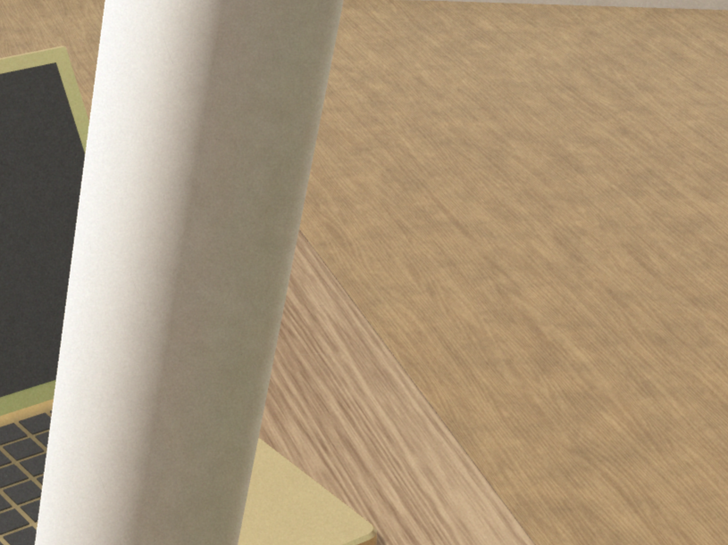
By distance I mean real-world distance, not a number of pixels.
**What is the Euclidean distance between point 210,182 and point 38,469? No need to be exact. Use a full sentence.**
Measured point to point, point 210,182 and point 38,469 are 0.62 m apart.

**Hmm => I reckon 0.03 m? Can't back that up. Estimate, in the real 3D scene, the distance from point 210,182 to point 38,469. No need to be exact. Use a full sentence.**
The segment joining point 210,182 and point 38,469 has a length of 0.62 m.

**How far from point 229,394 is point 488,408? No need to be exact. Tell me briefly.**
From point 488,408 to point 229,394 it is 2.06 m.

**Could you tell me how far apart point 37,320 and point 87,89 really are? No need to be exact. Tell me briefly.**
From point 37,320 to point 87,89 it is 2.53 m.

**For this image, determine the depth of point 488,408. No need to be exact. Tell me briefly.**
Point 488,408 sits 2.43 m from the camera.

